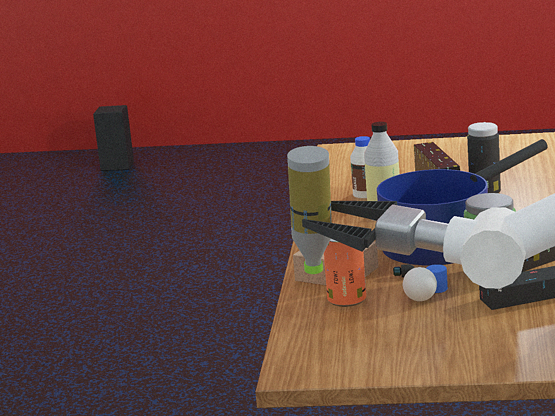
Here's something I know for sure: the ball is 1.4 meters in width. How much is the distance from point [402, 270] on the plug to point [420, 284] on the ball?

About 0.13 meters, straight-line.

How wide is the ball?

1.4 meters can't be right. It looks like about 0.06 meters.

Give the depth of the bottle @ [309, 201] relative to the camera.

Its depth is about 2.19 meters.

